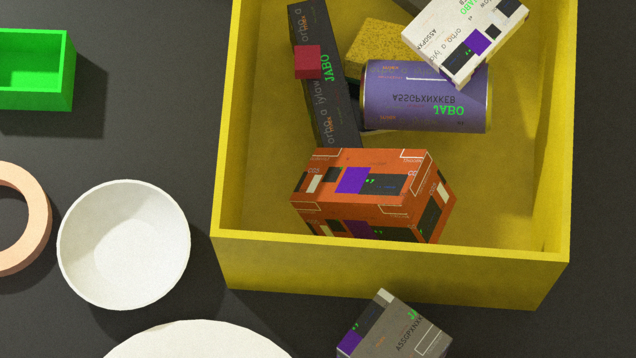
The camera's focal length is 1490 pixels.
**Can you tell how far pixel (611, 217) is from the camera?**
1.47 m

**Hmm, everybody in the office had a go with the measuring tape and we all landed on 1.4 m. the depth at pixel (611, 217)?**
1.4 m

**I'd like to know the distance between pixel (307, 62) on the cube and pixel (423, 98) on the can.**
0.11 m

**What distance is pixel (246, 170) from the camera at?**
1.41 m

